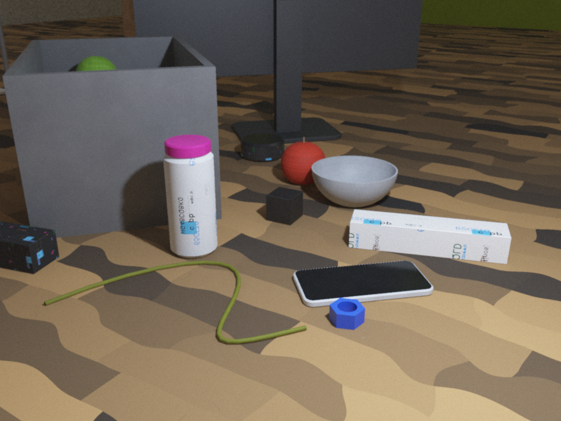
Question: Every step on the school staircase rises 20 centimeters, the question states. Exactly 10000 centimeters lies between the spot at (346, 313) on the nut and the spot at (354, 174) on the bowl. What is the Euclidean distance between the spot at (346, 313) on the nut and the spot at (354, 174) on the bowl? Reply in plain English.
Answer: It looks closer to 40.9 centimeters, so I'd double-check that 10000 centimeters.

